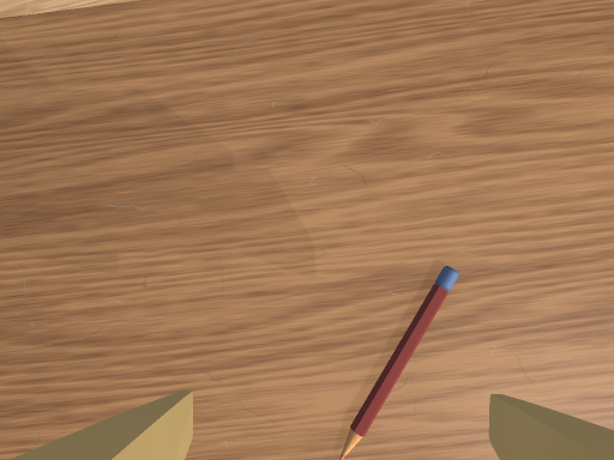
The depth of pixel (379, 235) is 21.7 cm.
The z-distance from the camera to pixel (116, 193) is 22.2 cm.
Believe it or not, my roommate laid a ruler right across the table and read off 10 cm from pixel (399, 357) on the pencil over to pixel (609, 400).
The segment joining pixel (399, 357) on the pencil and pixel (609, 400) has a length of 10 cm.
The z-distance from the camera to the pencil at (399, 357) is 20.4 cm.
